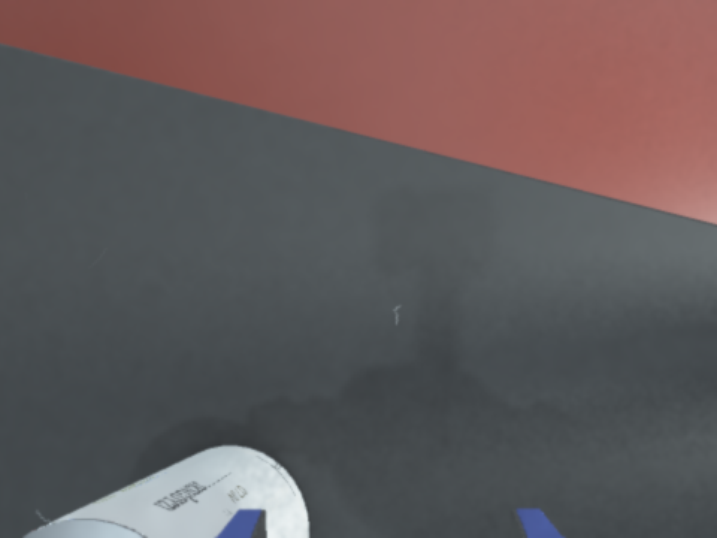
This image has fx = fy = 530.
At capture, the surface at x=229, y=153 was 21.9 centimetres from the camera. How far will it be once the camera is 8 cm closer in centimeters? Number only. 13.9
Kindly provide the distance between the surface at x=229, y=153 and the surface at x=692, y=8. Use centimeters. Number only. 87.8
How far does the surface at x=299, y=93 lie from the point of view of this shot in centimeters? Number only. 87
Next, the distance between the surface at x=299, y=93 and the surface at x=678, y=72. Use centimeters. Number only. 59.1
